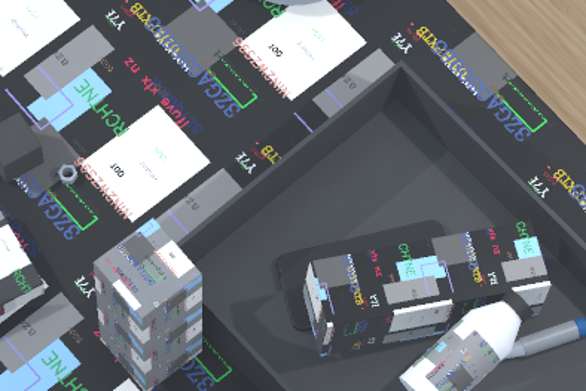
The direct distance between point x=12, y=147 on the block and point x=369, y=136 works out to 0.34 m.
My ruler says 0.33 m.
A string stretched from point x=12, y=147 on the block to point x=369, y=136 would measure 0.33 m.
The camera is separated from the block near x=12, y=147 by 2.77 m.
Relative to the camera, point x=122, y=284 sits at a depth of 2.56 m.
